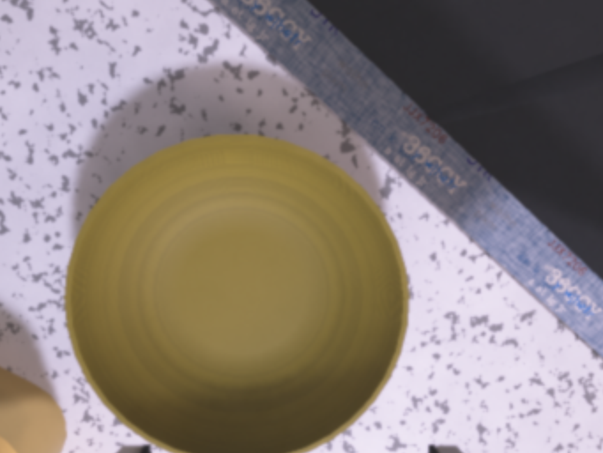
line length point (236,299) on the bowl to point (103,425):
4 inches
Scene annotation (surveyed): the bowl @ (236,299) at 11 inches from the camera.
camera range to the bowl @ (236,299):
11 inches
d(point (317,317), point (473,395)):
4 inches
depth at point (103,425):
11 inches
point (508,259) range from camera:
38 inches
